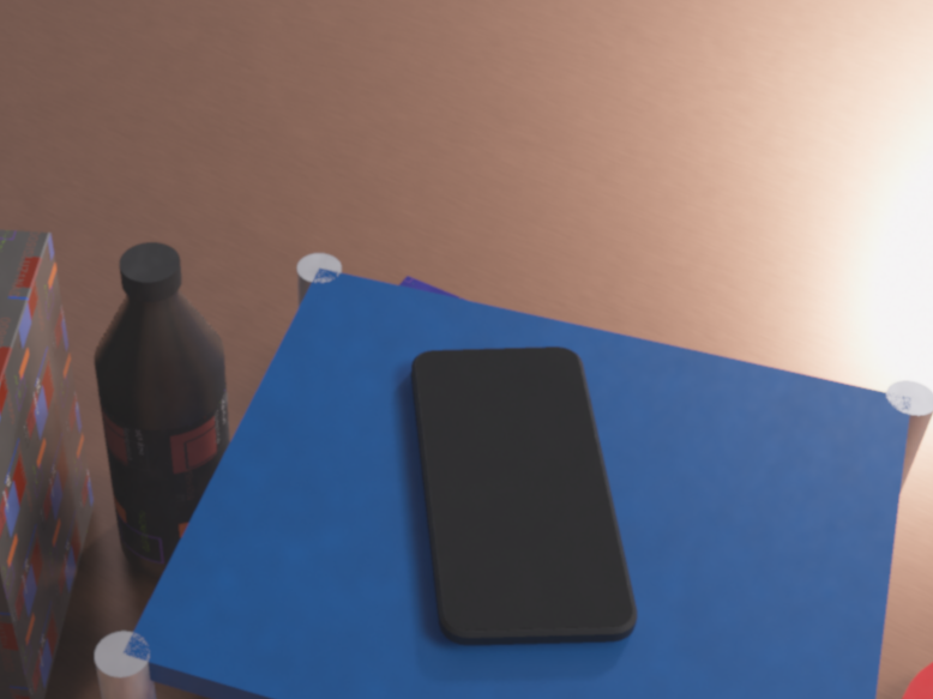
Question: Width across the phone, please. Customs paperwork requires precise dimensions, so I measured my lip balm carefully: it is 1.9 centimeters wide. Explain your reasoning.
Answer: Depth: about 61.0 cm
Edge pixels: (426, 506), (610, 486)
Size in the image = sqrt((610 - 426)^2 + (506 - 486)^2) = 185 px
Focal length: about 1580 px
Real size = depth * size in the image / focal length = 61.0 * 185 / 1580 = 7.1 cm
